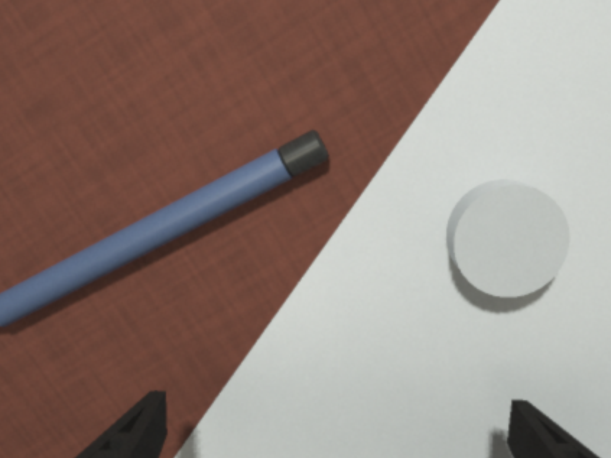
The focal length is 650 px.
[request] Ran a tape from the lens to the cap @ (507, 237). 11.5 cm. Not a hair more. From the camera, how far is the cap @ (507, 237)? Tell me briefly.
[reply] That's 11.5 cm.
